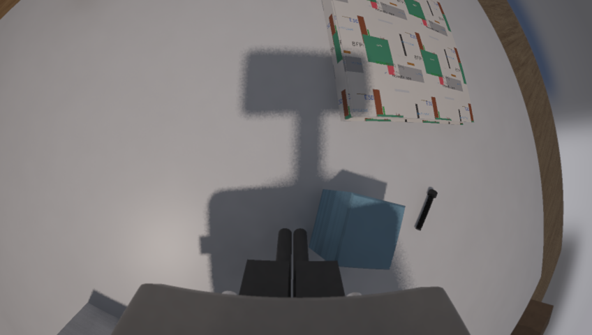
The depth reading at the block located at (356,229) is 0.103 meters.
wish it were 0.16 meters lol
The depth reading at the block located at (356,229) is 0.103 meters.
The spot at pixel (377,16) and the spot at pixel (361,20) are 0.018 meters apart.
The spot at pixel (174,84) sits 0.114 meters from the camera.
